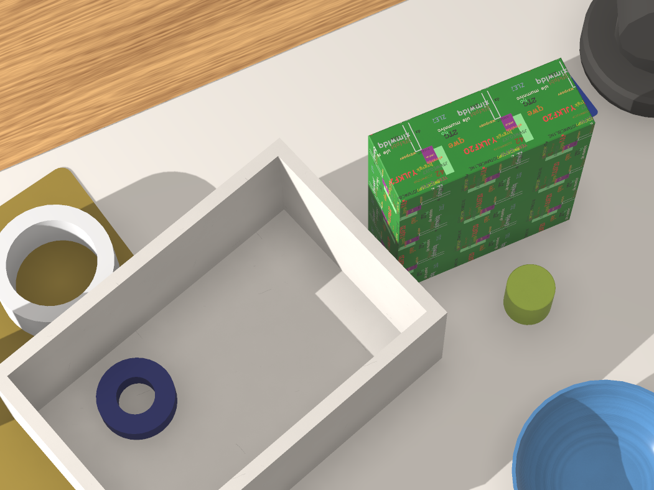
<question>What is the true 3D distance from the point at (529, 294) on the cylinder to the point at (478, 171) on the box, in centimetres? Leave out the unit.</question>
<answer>18</answer>
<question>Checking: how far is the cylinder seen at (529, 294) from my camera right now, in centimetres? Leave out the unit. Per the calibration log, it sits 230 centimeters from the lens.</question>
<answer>230</answer>
